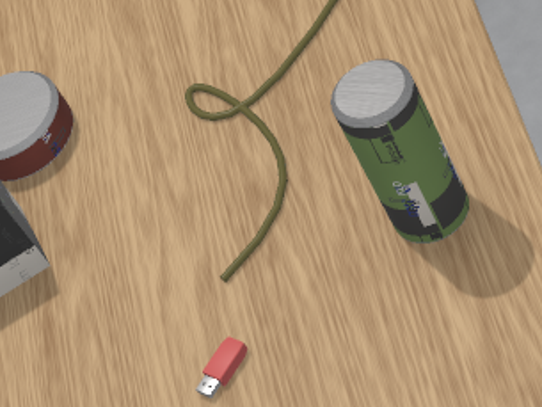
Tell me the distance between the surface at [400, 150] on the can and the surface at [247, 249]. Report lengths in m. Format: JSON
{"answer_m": 0.169}

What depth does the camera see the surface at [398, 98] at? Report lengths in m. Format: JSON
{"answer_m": 1.146}

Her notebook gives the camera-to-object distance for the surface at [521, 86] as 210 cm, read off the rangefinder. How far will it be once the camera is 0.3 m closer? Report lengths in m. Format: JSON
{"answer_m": 1.8}

